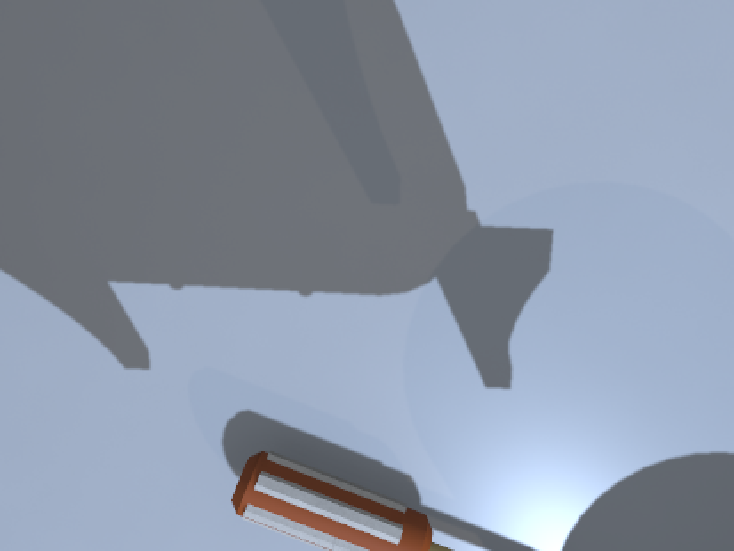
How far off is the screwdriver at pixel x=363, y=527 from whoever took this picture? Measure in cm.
It's 17.6 centimeters away.
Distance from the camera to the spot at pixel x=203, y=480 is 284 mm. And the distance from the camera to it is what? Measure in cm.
28.4 centimeters from the camera.
